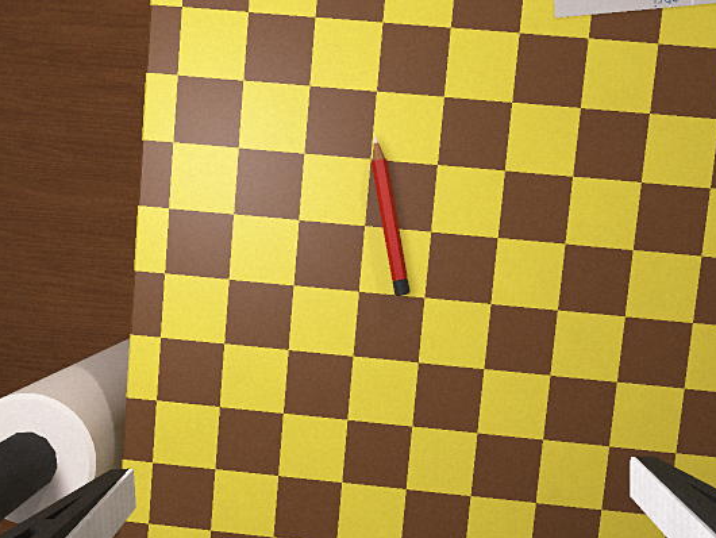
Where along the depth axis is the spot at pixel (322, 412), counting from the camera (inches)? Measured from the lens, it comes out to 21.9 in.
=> 21.9 in
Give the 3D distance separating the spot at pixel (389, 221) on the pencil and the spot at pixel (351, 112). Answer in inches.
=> about 4 in
